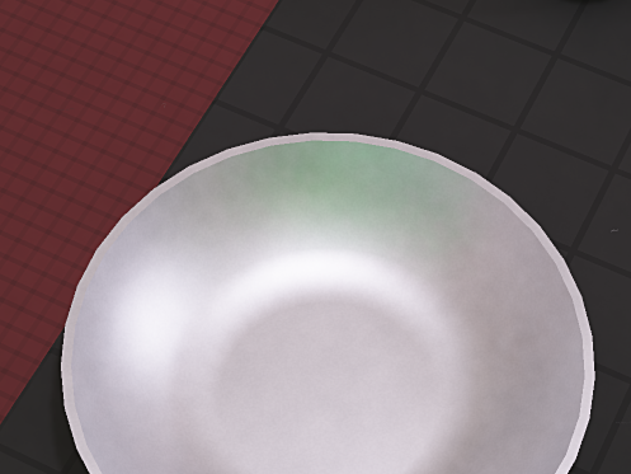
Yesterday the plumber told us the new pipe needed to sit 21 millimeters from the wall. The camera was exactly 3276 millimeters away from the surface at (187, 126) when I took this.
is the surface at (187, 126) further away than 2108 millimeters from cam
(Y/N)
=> Y
